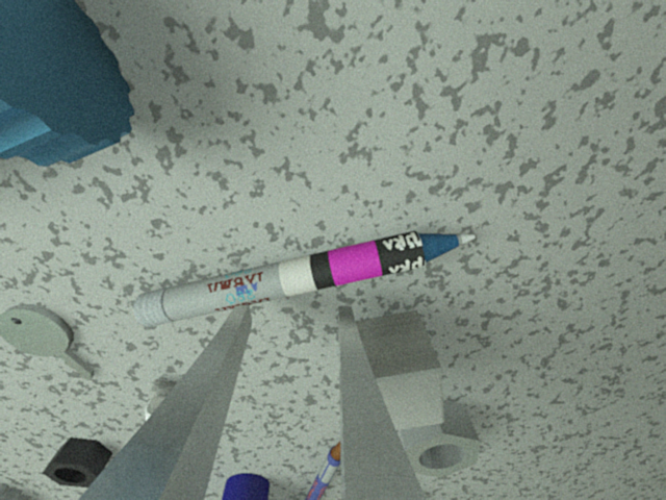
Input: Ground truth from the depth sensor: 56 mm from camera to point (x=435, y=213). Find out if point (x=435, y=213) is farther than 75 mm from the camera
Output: no
